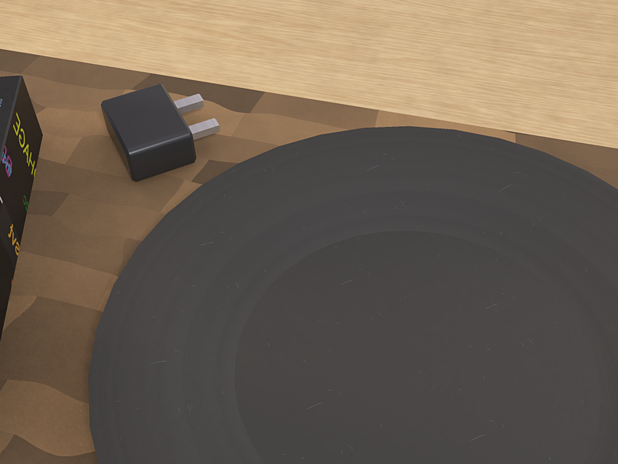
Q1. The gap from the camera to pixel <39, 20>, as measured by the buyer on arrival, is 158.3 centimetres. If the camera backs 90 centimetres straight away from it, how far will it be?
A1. 248.3 centimetres

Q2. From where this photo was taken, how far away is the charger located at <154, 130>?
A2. roughly 38.7 centimetres

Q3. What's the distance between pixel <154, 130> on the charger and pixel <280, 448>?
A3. roughly 17 centimetres

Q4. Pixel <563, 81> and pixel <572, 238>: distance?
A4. roughly 115.2 centimetres

